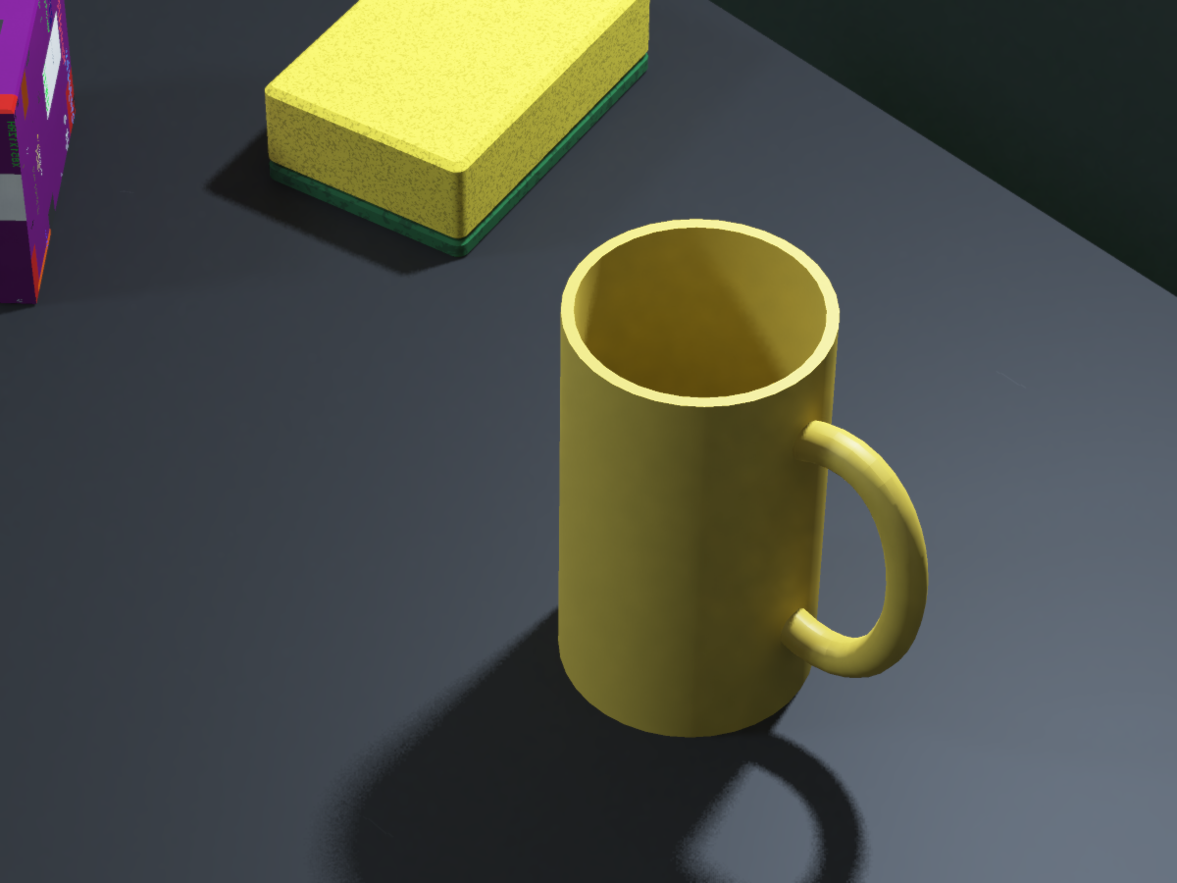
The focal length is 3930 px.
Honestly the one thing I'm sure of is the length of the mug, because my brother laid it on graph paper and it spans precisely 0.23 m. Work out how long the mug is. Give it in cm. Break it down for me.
Actual size ≈ 23.0 cm (from the question)
Answer: 23.0 cm
